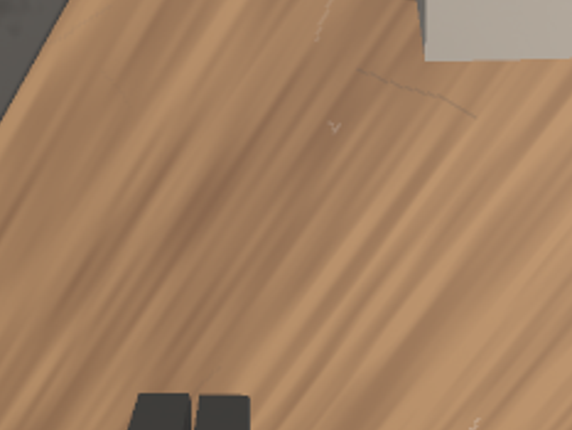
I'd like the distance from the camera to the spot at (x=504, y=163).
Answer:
10.1 in
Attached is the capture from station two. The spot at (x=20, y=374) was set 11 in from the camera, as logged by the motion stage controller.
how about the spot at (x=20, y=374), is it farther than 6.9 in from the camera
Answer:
yes
